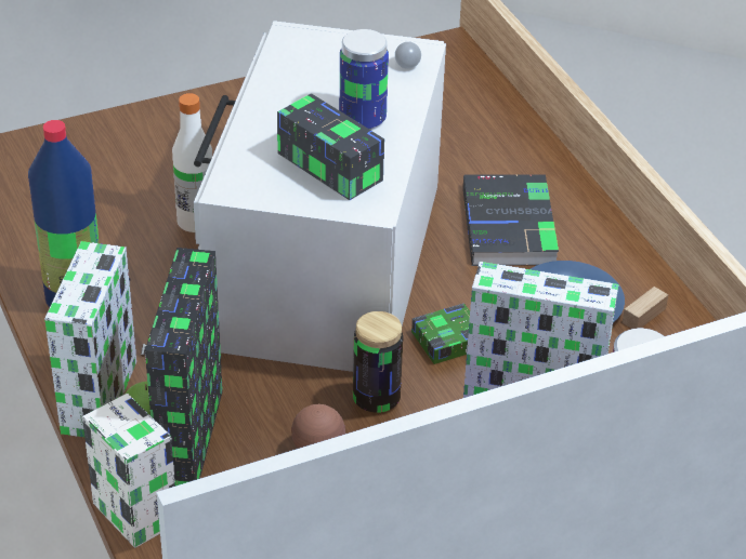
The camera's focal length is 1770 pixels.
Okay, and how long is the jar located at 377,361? Around 0.15m.
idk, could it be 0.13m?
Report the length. Around 0.15m.
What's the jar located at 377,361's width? Around 0.07m.
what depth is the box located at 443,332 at Around 2.56m.
